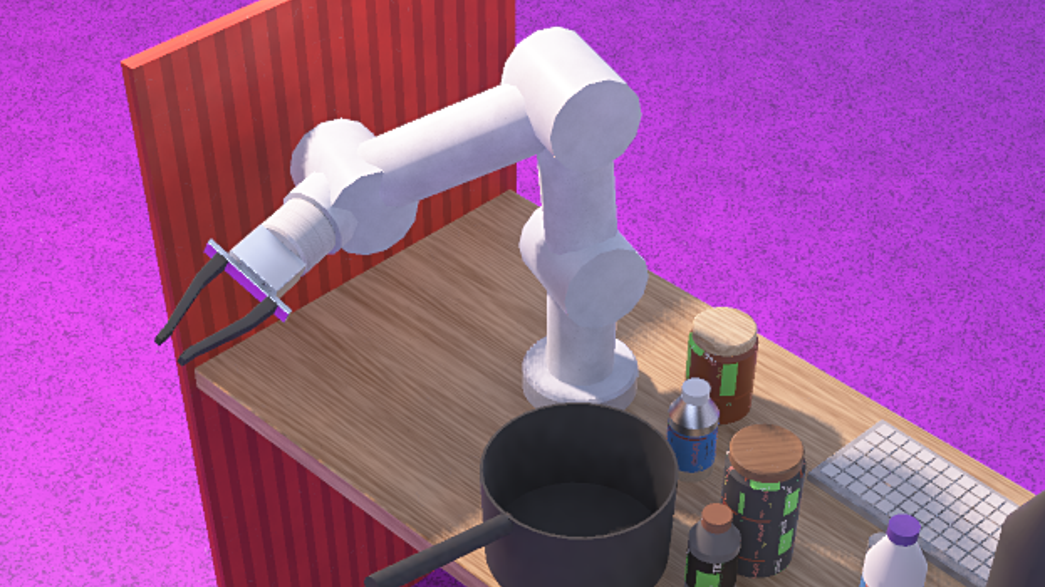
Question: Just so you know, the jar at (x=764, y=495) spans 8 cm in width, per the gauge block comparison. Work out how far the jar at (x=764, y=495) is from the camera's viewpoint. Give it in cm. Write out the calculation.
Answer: Actual span ≈ 8.0 cm (given)
Endpoints: (722, 496), (799, 505)
Span in pixels = sqrt((799 - 722)^2 + (505 - 496)^2) = 78 px
Focal length ≈ 1740 px
Depth = focal length * actual span / span in pixels = 1740 * 8.0 / 78 = 178.5 cm
